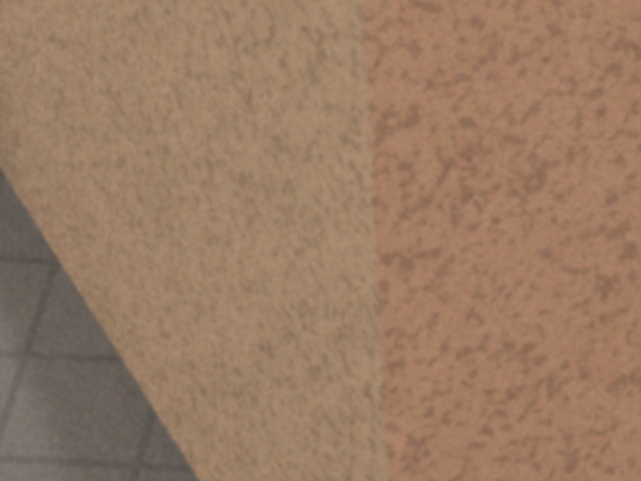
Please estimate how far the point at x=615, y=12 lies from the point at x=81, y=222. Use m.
approx. 0.248 metres
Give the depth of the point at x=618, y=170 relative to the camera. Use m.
approx. 0.424 metres
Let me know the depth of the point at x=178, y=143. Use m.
approx. 0.503 metres
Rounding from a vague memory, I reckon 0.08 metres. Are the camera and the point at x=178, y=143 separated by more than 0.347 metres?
yes
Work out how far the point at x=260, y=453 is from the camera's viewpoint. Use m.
approx. 0.526 metres
